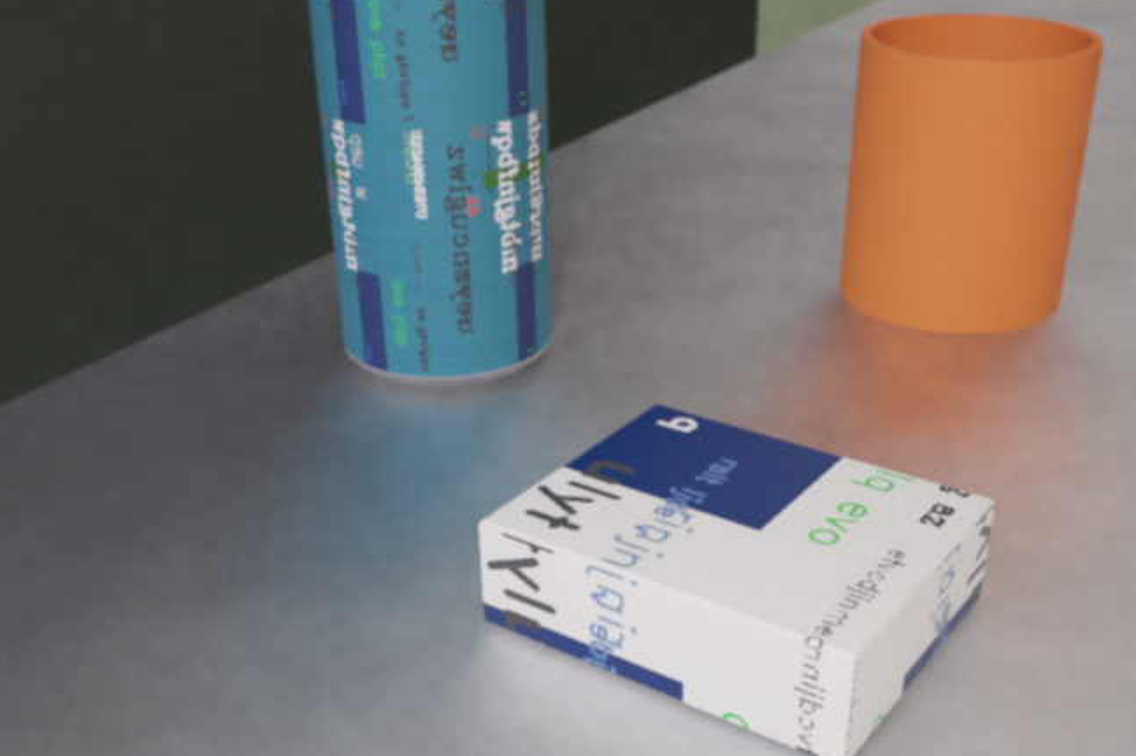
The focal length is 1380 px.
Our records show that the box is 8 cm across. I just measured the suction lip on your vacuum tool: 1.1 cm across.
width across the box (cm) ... 8
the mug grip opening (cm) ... 6
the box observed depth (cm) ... 24
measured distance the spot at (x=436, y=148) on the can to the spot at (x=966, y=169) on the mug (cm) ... 14
